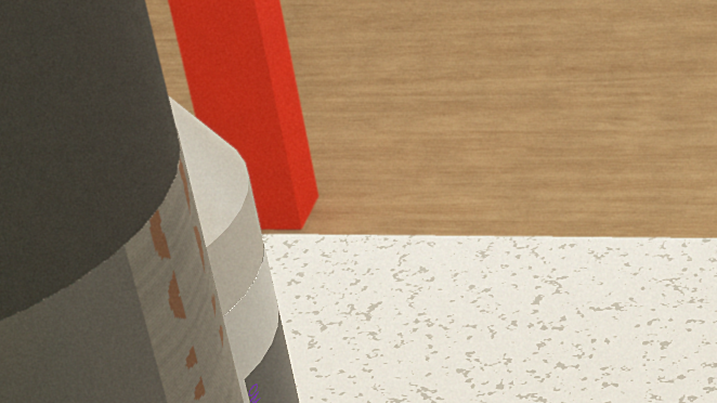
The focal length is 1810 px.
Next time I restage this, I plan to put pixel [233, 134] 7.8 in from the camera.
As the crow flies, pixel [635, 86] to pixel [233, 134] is 21.8 in.
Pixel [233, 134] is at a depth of 83.2 in.
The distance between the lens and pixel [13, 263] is 8.4 in.
